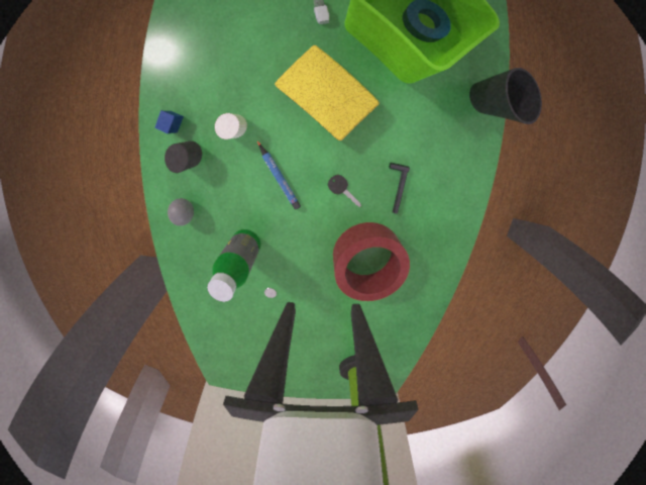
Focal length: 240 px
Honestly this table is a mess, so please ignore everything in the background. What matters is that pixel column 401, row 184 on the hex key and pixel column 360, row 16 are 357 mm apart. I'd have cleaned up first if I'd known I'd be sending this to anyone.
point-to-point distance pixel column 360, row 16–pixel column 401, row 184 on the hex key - 357 mm
